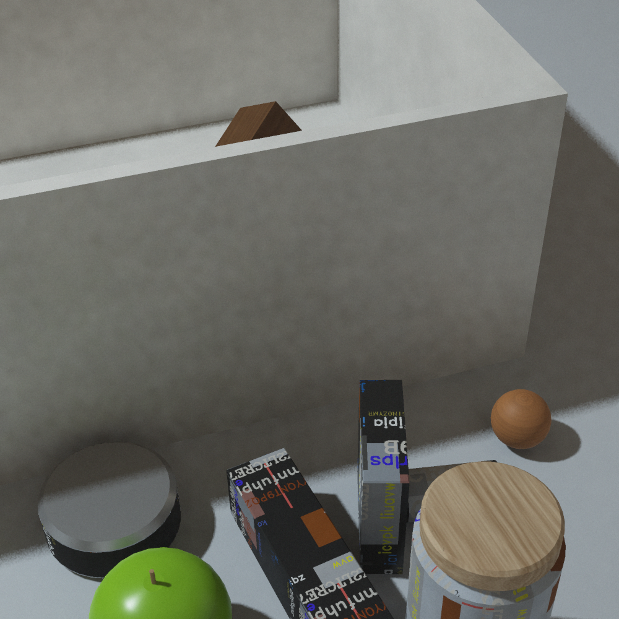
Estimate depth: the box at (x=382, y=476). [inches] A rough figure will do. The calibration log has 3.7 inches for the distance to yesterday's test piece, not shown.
23
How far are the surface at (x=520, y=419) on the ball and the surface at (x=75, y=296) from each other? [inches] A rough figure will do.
12
